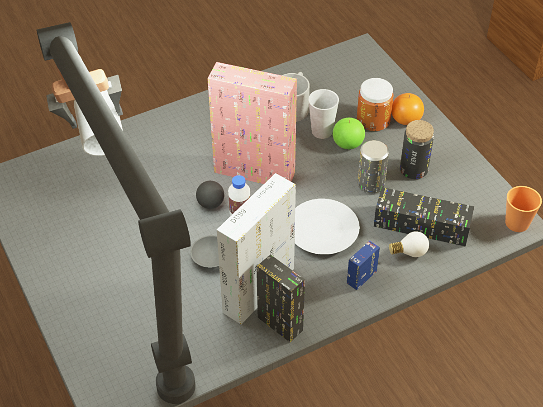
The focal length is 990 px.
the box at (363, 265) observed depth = 7 ft
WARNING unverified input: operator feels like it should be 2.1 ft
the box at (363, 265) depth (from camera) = 7 ft
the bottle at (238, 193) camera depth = 7.4 ft
